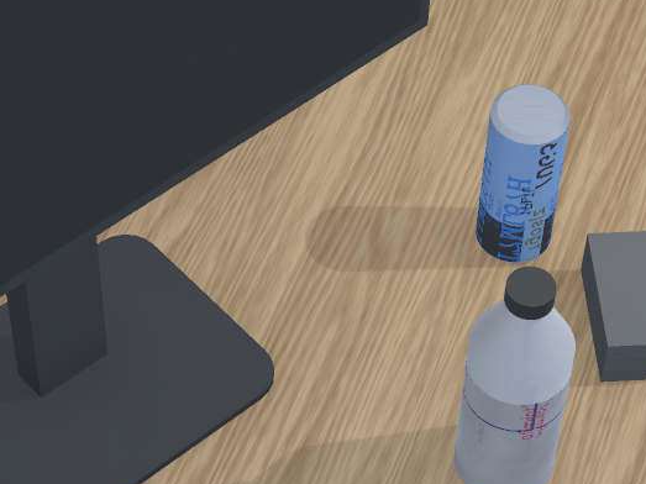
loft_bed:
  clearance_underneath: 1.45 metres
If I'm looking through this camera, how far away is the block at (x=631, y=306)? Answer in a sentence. It's about 1.48 metres away.
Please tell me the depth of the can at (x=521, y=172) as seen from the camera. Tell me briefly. Looks like 1.47 metres.
